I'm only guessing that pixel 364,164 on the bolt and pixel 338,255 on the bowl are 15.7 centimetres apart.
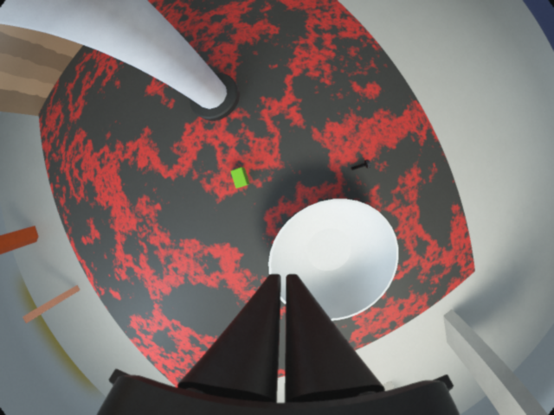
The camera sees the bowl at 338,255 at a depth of 35.9 centimetres.
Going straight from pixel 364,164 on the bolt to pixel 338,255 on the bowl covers 16.3 centimetres.
